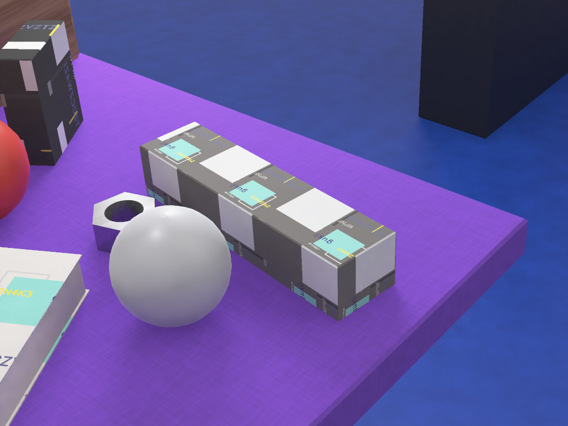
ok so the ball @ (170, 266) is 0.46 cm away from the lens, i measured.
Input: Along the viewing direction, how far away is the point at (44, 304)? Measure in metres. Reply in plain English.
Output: That's 0.479 m.
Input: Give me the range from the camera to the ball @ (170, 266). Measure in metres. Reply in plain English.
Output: Roughly 0.458 m. The 0.46 cm figure must have the wrong number or unit.
